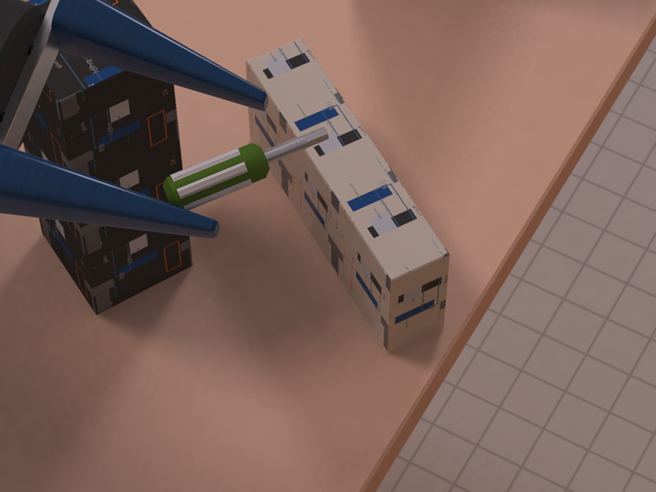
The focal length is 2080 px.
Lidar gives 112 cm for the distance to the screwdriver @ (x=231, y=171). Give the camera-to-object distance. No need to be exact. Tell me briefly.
Based on your figure, 112 cm.
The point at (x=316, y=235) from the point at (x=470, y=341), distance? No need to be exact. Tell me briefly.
It comes to 100 cm.
